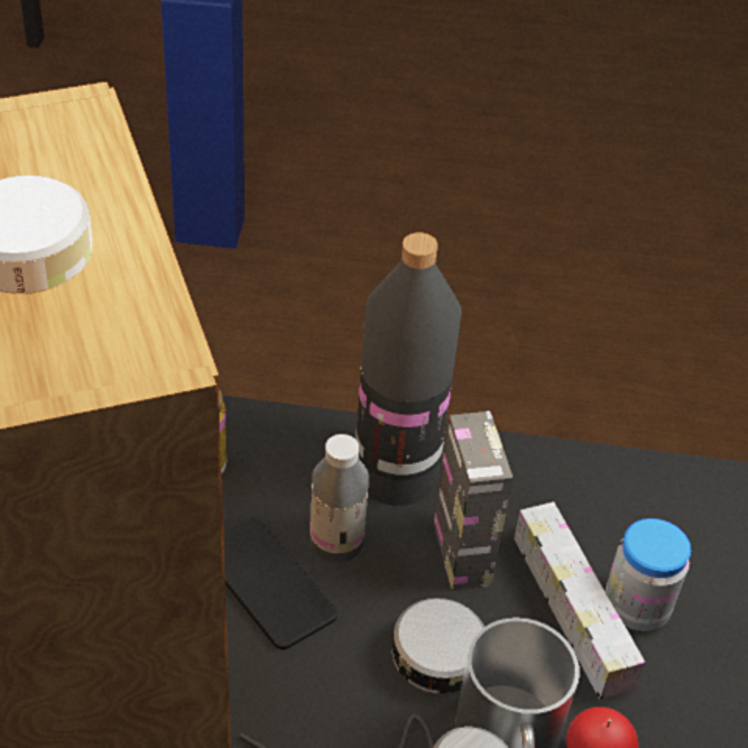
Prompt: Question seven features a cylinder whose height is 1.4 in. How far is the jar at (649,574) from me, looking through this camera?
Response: About 48.4 in.

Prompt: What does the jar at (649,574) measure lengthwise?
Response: It's about 4.2 in long.

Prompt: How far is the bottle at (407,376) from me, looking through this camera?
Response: That's 49.8 in.

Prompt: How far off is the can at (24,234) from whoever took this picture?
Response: 34.1 in.

